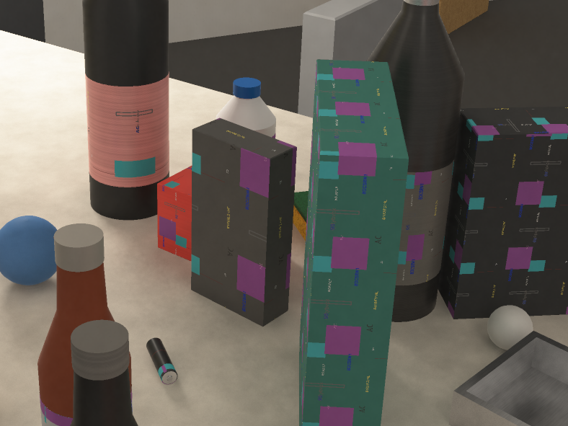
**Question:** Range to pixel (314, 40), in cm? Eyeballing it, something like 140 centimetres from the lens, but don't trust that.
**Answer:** 209.2 cm

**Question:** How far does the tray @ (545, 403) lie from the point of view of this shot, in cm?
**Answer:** 88.6 cm

